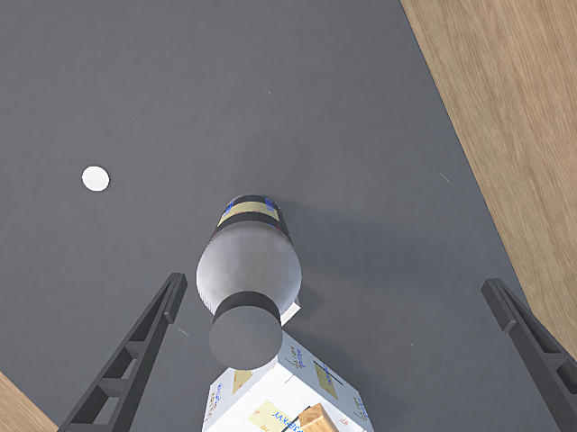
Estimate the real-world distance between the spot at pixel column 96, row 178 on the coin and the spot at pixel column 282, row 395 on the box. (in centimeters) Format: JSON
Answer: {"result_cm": 26.3}
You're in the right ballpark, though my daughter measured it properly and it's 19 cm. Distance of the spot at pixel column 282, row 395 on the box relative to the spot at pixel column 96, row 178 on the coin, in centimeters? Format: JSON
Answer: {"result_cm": 19}
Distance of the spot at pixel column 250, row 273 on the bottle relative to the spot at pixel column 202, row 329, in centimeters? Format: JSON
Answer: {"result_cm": 15.8}
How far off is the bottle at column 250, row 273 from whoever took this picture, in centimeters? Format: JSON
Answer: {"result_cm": 11.1}
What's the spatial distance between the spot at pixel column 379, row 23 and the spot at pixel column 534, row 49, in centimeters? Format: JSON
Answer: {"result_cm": 85.6}
